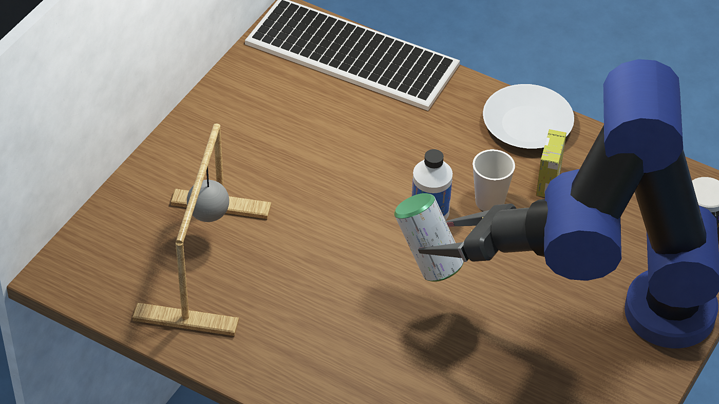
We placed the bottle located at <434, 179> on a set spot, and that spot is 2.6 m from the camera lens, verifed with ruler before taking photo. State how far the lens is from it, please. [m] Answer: 2.6 m.
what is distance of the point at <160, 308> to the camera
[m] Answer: 2.53 m.
